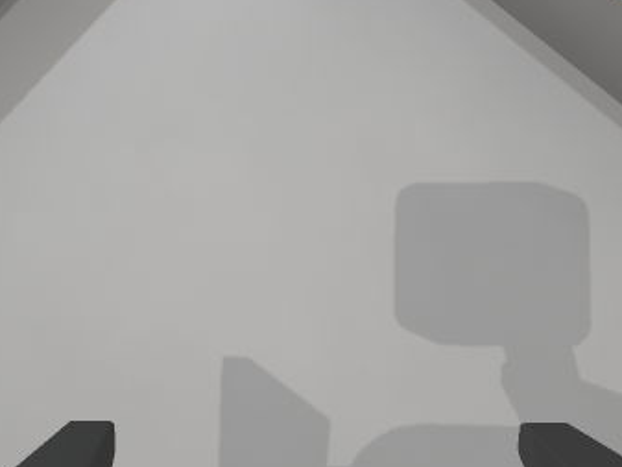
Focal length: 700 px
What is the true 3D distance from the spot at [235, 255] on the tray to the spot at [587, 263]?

about 85 millimetres

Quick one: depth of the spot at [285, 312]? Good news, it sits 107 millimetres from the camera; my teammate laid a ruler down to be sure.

107 millimetres

